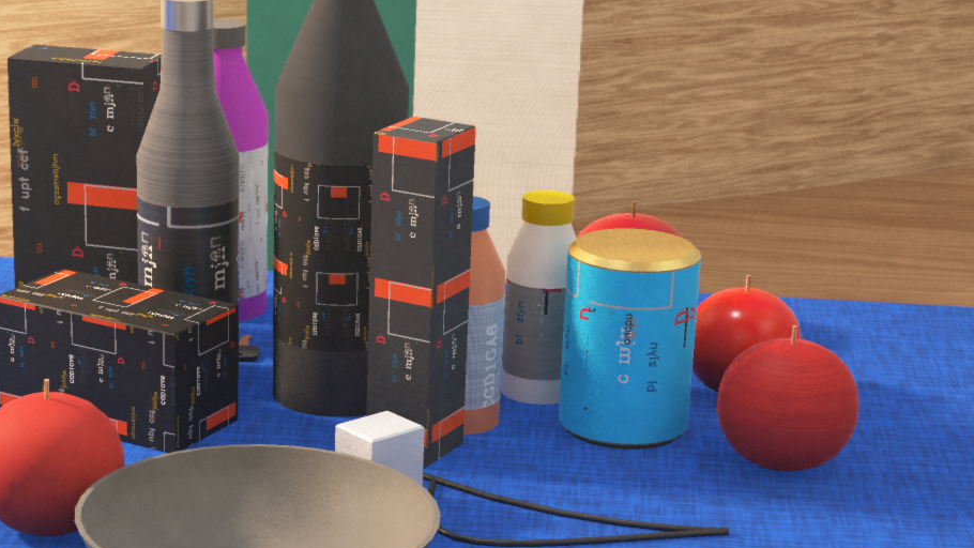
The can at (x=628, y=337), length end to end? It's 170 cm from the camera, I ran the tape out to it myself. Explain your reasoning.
Depth ~ 170.0 cm, as given
Opposite edges: (623, 449), (635, 230)
Apparent size = sqrt((635 - 623)**2 + (449 - 230)**2) = 219 px
Focal length ~ 2320 px
Physical size = depth * apparent size / focal length = 170.0 * 219 / 2320 = 16.0 cm
